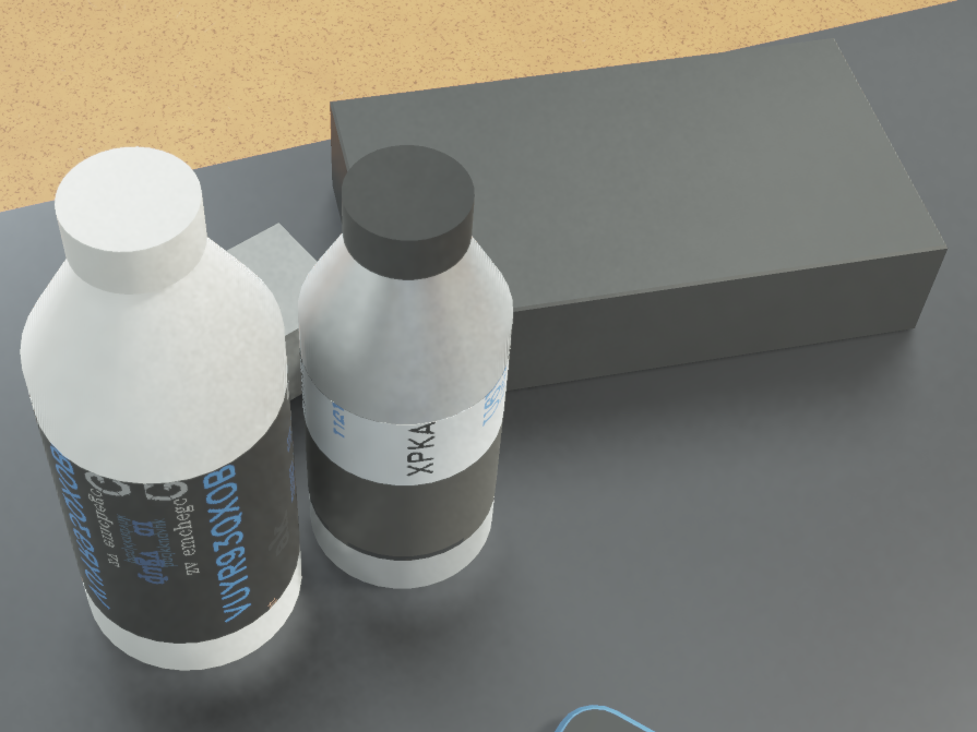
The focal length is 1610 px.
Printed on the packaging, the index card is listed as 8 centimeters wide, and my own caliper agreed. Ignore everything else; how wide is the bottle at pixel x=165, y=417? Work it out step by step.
Depth ≈ 36.9 cm
Endpoints: (43, 441), (287, 374)
Span in the image = √((287 − 43)² + (441 − 374)²) = 253 px
Actual span = depth × span in the image / focal length = 36.9 × 253 / 1610 = 5.8 cm
